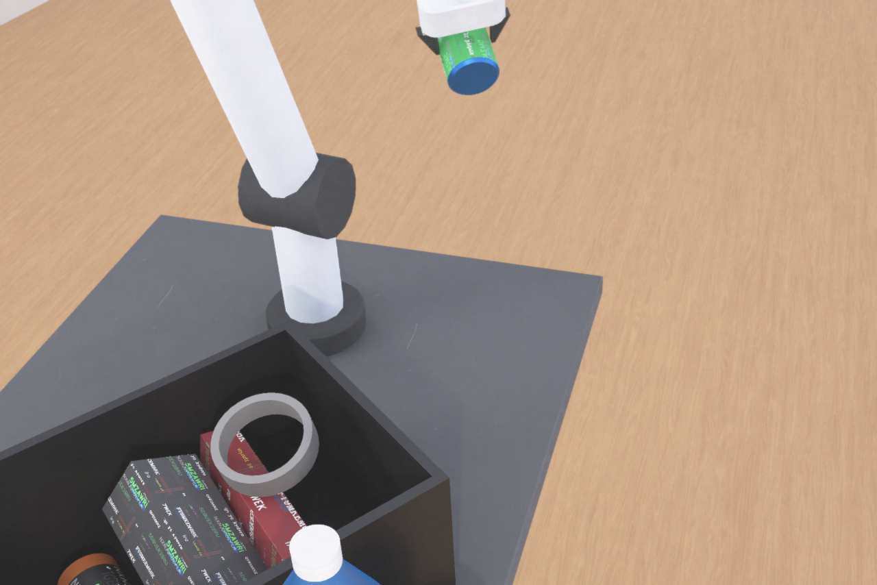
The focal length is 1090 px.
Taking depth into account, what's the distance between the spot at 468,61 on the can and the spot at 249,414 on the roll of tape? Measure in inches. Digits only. 27.1
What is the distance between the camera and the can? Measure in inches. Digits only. 58.4
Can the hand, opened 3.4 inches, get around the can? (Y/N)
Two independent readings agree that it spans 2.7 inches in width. Y.
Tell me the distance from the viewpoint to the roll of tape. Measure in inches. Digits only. 37.4
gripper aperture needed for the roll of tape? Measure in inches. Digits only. 3.4
